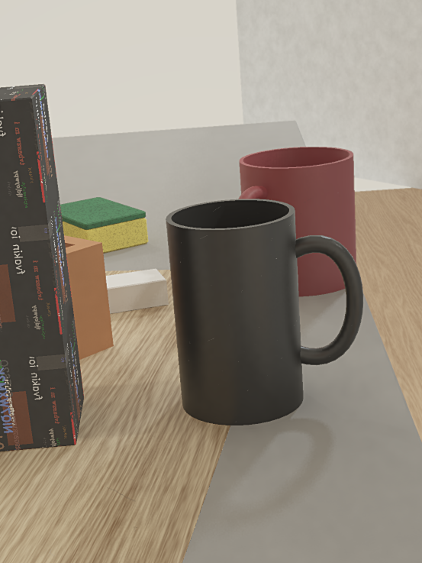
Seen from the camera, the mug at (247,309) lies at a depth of 55cm.
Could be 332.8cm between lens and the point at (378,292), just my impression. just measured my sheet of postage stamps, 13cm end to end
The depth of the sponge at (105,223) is 94.4cm.
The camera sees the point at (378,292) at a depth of 361.4cm.
